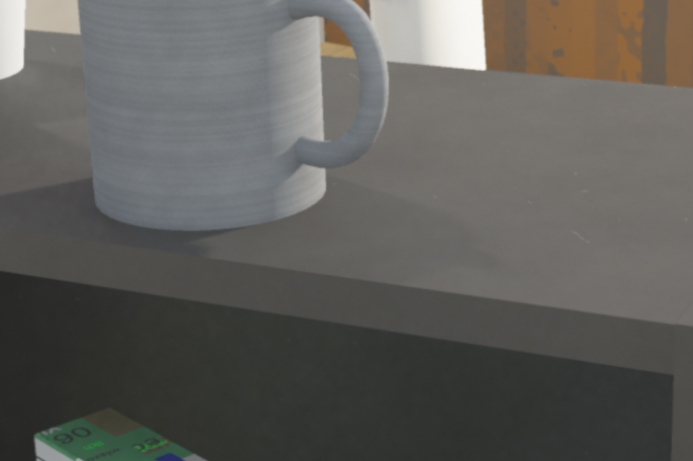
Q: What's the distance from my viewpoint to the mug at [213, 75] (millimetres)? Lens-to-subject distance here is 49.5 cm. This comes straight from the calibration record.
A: 495 millimeters
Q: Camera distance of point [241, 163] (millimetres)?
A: 505 millimeters
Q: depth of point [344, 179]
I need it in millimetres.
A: 548 millimeters
